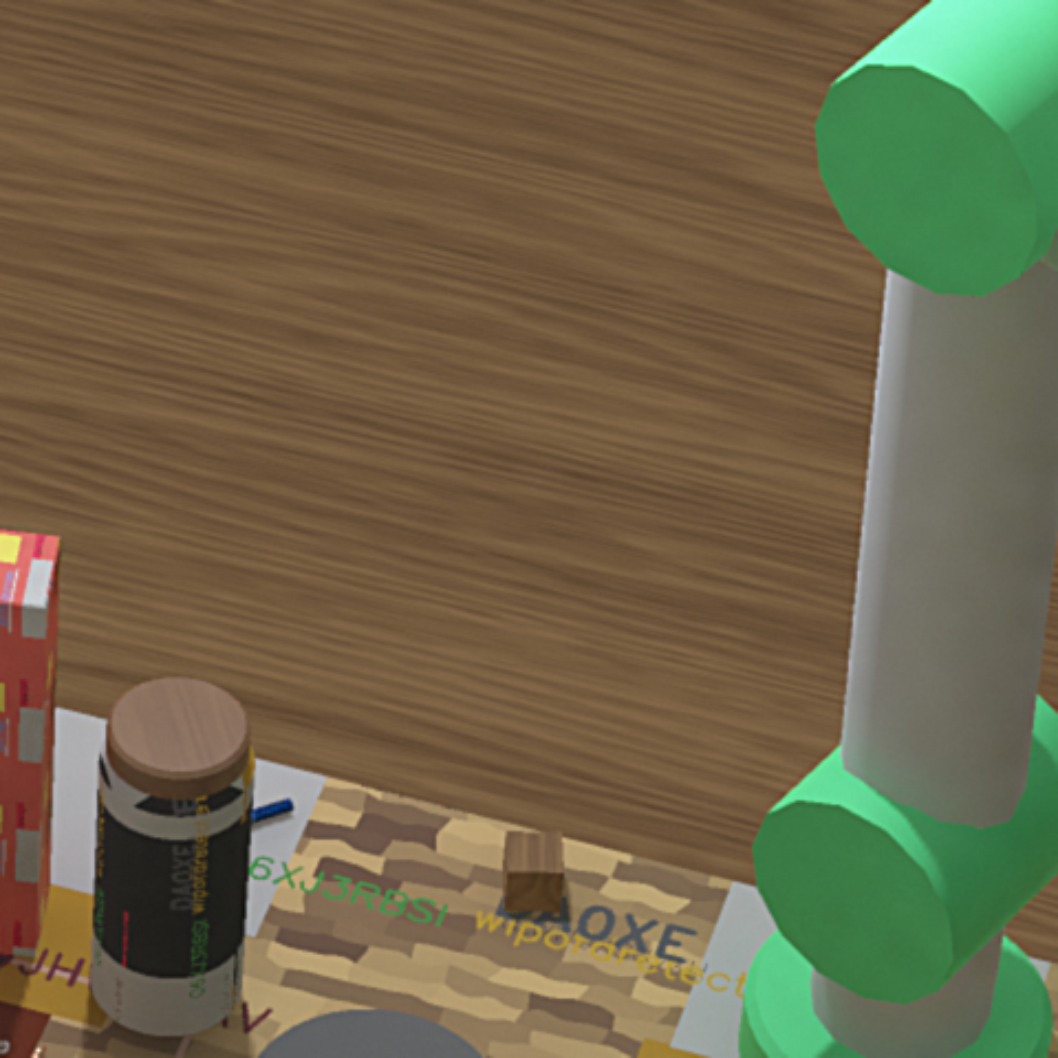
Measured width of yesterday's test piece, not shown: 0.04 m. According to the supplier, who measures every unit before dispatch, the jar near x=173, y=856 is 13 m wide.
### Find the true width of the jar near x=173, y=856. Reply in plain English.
That 13 m doesn't fit this picture. I'd estimate 0.06 m.

